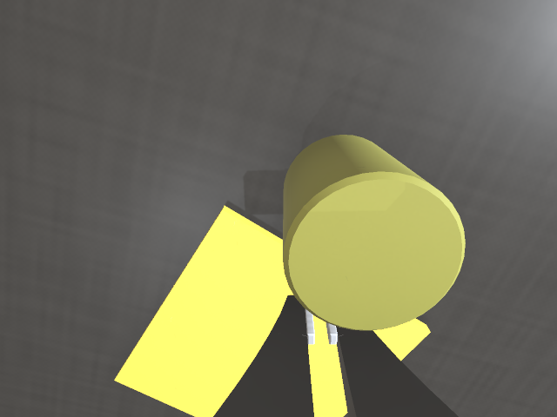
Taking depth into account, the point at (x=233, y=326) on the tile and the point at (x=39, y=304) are 8.3 centimetres apart.
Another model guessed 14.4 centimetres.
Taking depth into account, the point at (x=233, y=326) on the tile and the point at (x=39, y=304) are 8.3 centimetres apart.
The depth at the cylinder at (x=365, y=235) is 7.3 centimetres.
